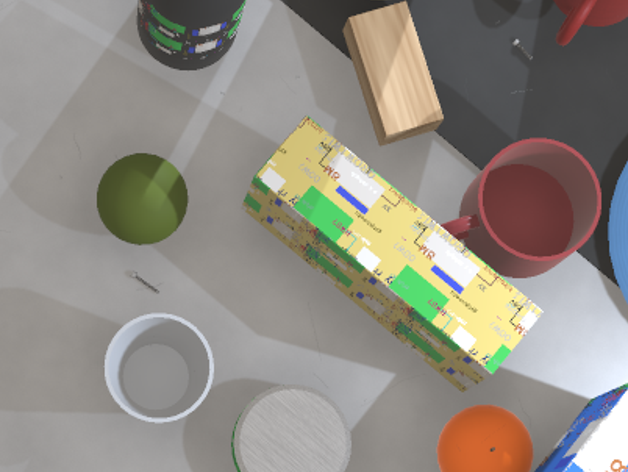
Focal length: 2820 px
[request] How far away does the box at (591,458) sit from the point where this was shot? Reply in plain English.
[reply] That's 1.93m.
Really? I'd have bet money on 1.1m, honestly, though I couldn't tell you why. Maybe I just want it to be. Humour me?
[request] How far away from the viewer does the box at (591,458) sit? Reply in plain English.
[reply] Somewhere near 1.93m.
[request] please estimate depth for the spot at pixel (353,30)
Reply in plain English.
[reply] Estimated at 2.06m.
